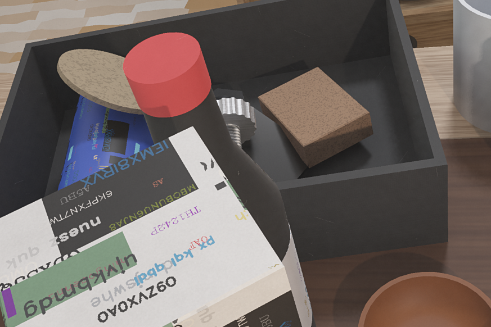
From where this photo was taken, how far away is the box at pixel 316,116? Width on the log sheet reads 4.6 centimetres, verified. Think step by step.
Actual size = 4.6 cm (from the question)
Endpoints: (284, 132), (351, 96)
Size in the image = sqrt((351 - 284)**2 + (132 - 96)**2) = 76 px
Focal length ~ 710 px
Depth = focal length * actual size / size in the image = 710 * 4.6 / 76 = 43.0 cm
